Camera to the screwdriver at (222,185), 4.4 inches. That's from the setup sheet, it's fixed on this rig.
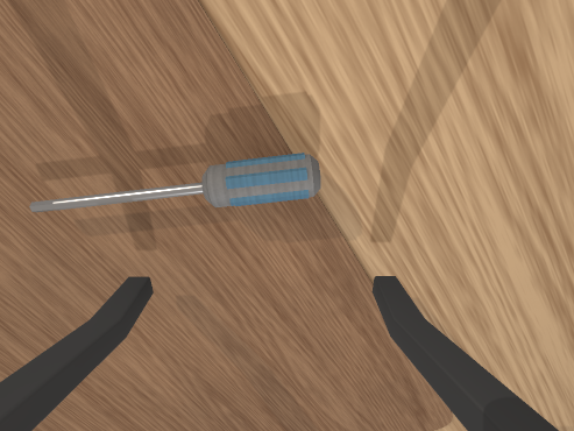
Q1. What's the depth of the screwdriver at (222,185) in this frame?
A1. The depth is 4.4 inches.

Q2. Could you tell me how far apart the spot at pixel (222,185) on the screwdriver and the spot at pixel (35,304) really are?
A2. It comes to 4.8 inches.

